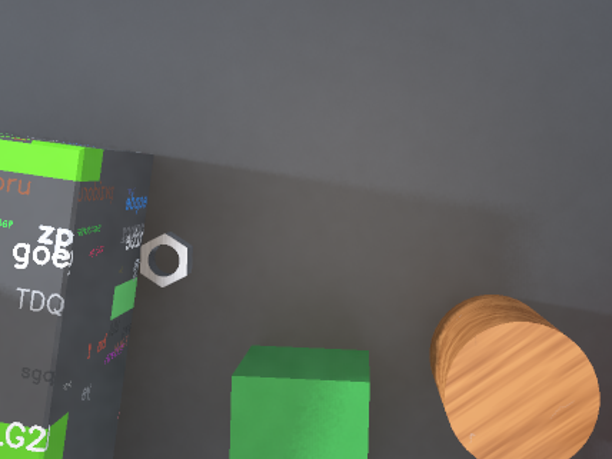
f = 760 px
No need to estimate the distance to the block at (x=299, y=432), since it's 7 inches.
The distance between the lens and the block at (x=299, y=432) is 7 inches.
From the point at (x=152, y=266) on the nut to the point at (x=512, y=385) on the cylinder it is 3.8 inches.
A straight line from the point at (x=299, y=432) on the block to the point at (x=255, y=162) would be 2.8 inches long.
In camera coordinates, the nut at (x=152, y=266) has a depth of 8.1 inches.
